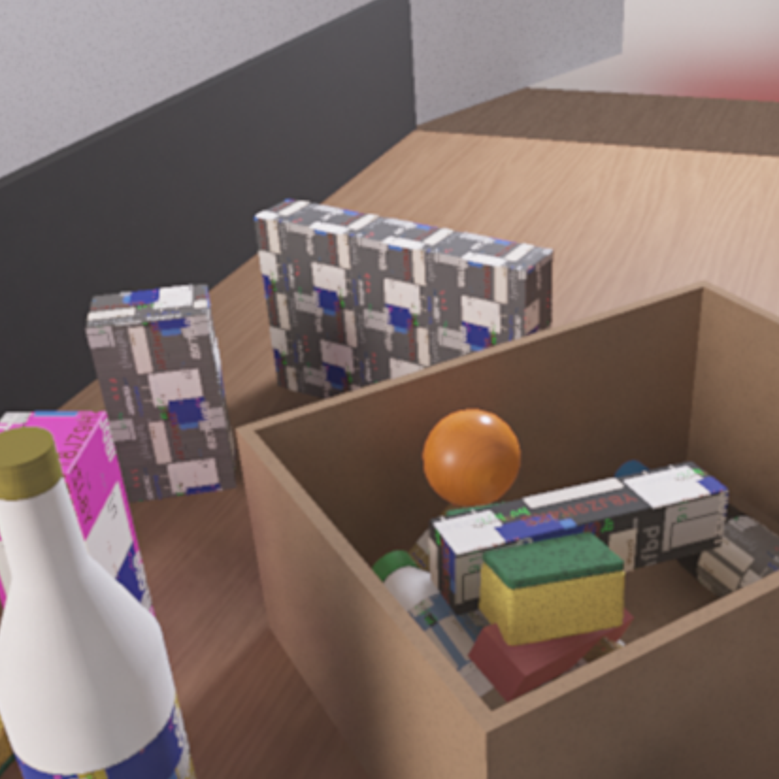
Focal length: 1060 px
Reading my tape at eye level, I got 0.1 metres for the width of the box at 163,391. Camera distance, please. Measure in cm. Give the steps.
Physical size: about 10.0 cm, as given
Edges: (104, 402), (222, 382)
Size in the image = sqrt((222 - 104)^2 + (402 - 382)^2) = 120 px
Distance from the camera = focal length * physical size / size in the image = 1060 * 10.0 / 120 = 88.3 cm
